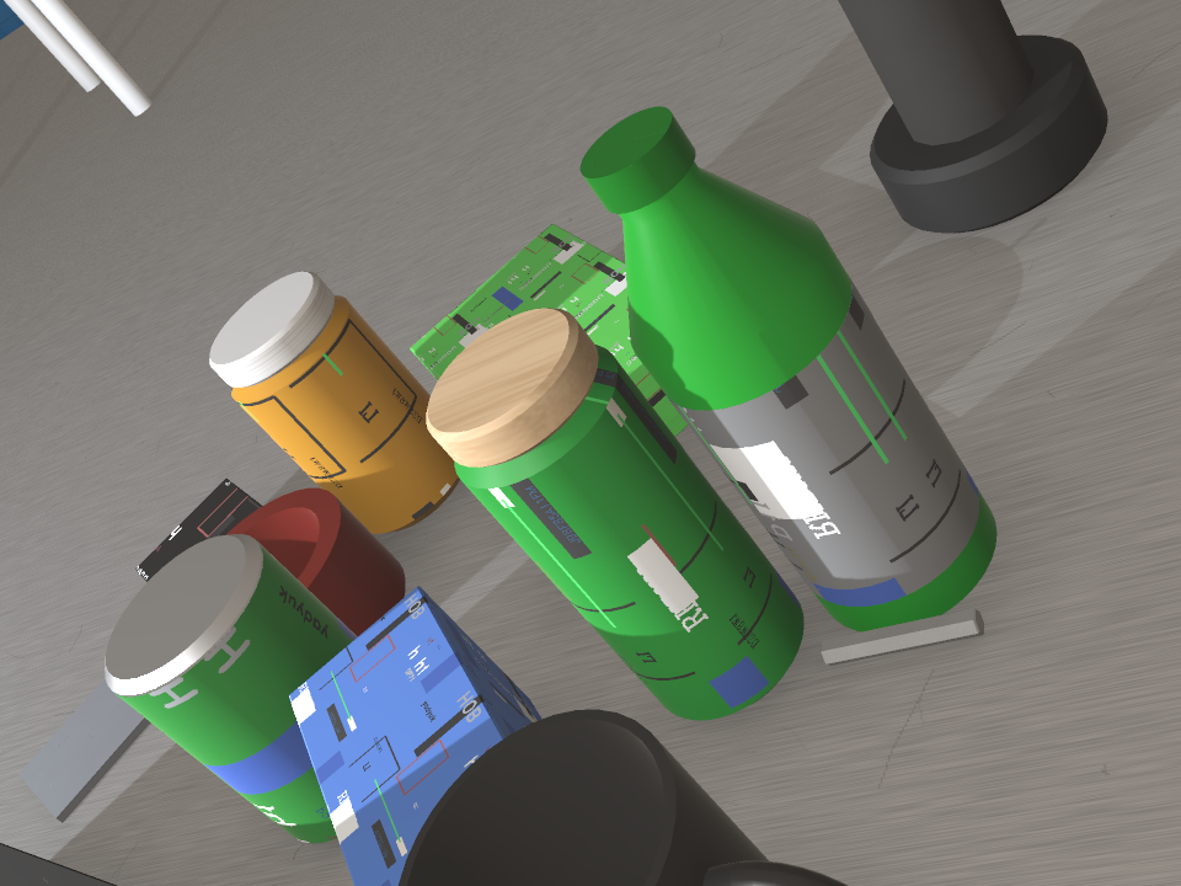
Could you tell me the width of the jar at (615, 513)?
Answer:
Looks like 58 millimeters.
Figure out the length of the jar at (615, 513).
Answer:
About 152 millimeters, I think.
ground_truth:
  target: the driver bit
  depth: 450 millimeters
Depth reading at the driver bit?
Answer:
450 millimeters from the camera.
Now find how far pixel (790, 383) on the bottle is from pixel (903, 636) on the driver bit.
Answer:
I get 102 millimeters.
